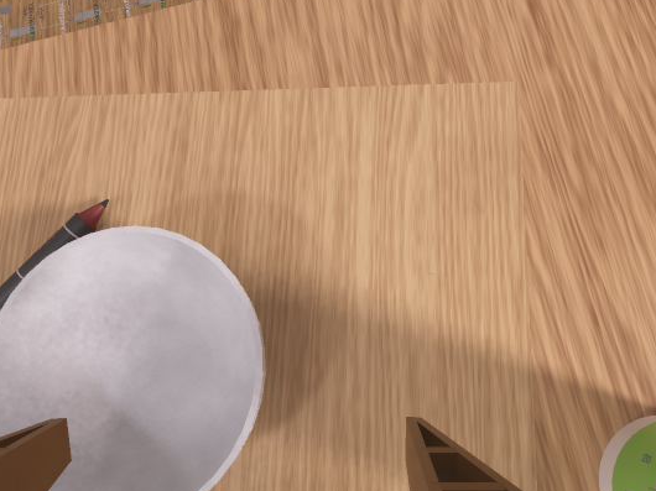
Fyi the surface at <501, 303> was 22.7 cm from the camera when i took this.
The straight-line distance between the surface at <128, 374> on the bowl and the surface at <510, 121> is 23.1 cm.
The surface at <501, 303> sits 22.7 cm from the camera.
